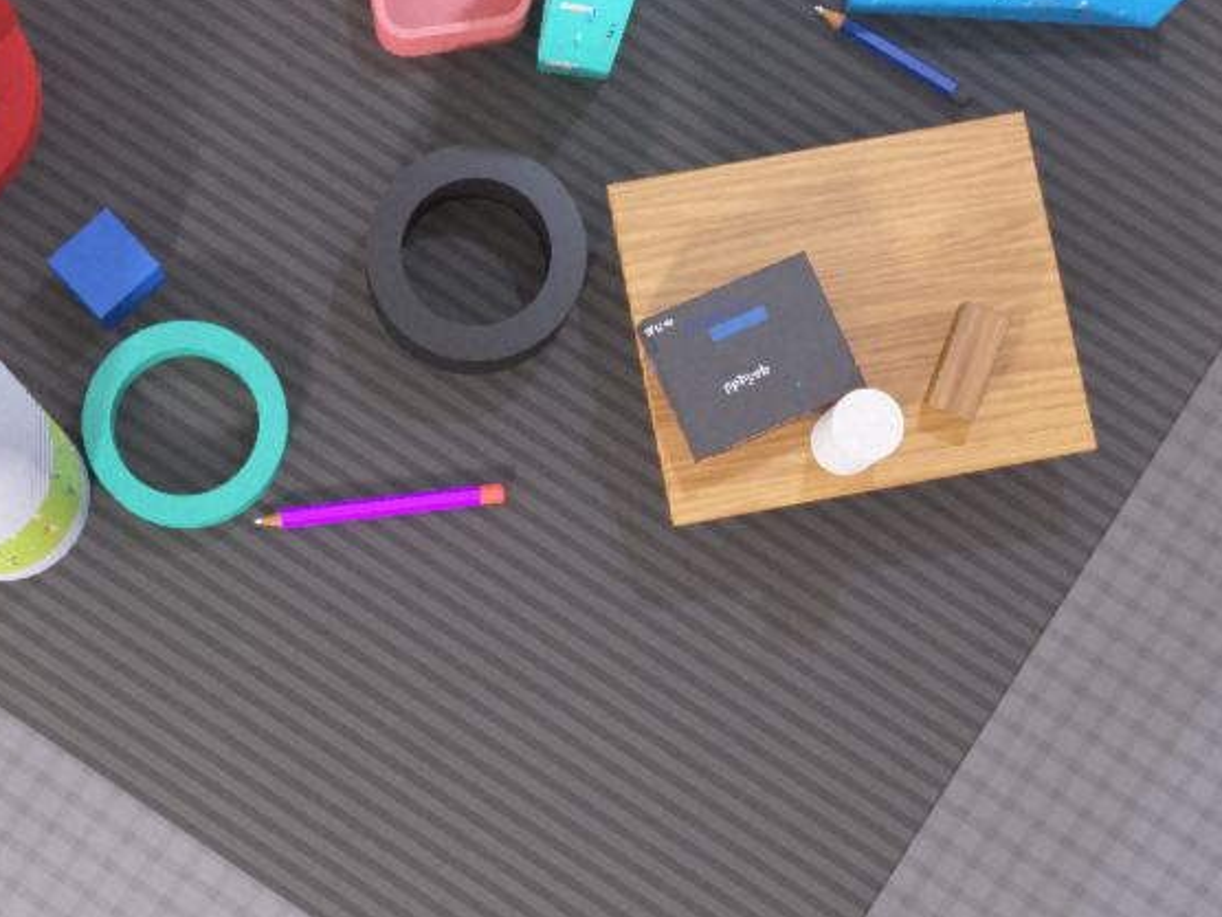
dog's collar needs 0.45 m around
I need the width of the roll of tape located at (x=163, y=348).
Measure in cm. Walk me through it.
Depth ≈ 133.5 cm
Edge pixels: (84, 424), (286, 424)
Apparent span = 286 − 84 = 202 px
Focal length ≈ 2630 px
True span = depth × apparent span / focal length = 133.5 × 202 / 2630 = 10.3 cm
